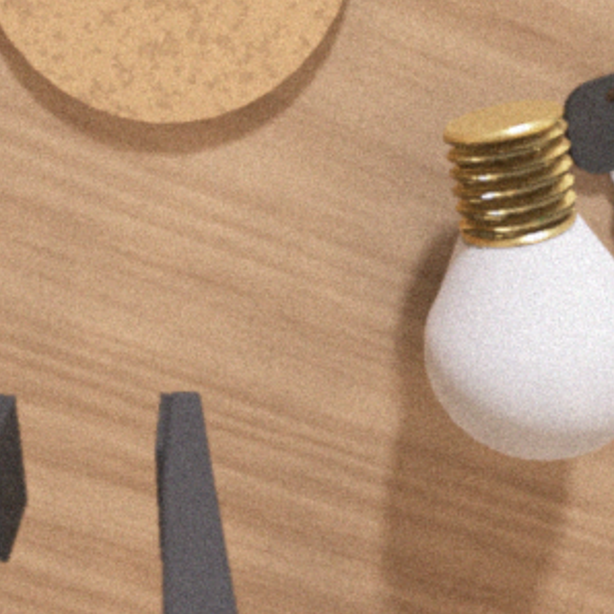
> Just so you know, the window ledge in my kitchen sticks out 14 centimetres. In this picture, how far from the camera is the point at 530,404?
Approximately 18.9 centimetres.
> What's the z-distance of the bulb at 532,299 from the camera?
It's 18.7 centimetres away.
